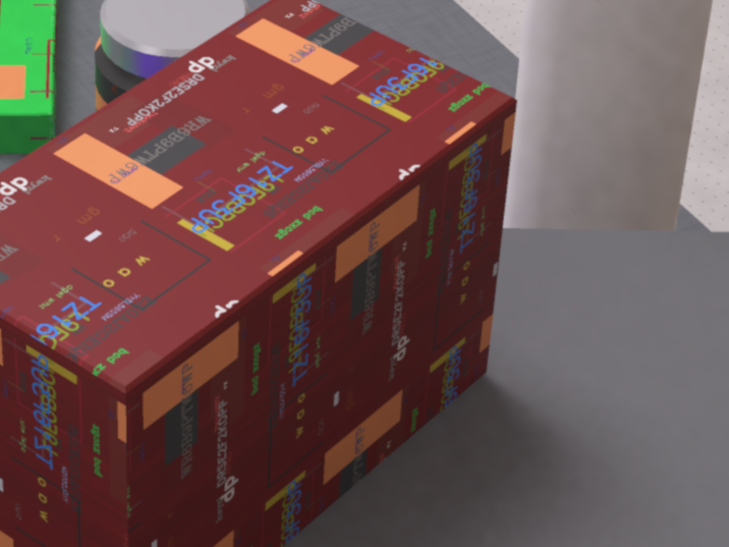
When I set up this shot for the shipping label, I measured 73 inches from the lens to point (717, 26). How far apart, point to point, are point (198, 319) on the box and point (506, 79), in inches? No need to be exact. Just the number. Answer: 21
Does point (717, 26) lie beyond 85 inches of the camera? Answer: No.
